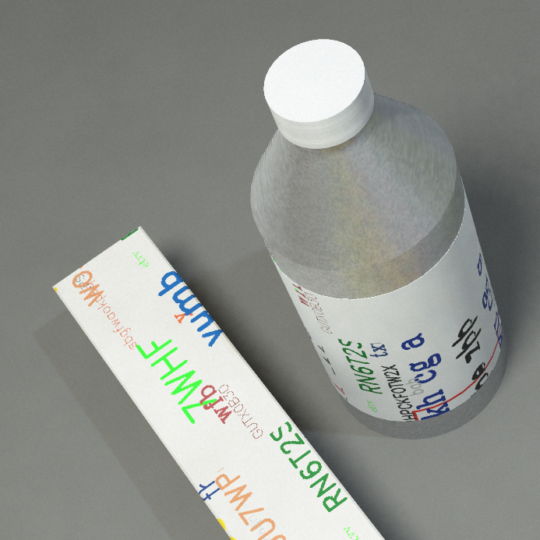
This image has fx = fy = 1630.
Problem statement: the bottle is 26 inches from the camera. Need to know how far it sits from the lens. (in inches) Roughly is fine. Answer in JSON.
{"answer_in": 26}
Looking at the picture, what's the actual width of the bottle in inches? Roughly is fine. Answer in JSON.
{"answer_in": 3}
